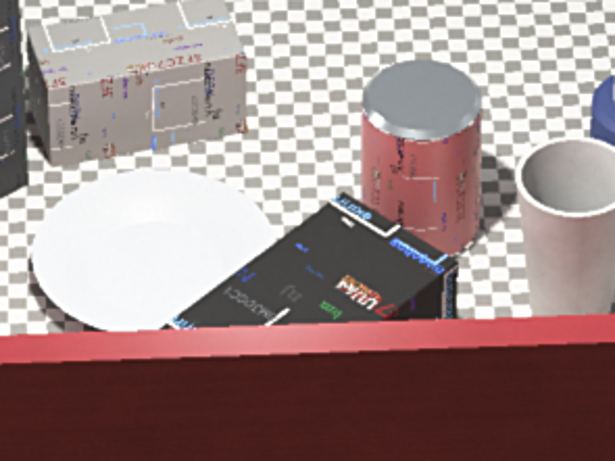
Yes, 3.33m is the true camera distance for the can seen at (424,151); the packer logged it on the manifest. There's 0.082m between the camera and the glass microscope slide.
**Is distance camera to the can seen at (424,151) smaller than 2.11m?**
nope

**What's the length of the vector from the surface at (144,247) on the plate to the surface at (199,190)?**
roughly 0.05m

